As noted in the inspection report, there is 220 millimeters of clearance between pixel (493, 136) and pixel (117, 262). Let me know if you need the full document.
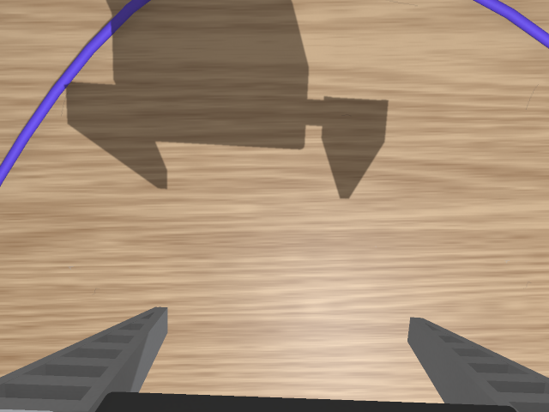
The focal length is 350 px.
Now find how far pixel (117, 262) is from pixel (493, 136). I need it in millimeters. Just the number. 220
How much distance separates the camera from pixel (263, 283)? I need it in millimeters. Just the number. 202
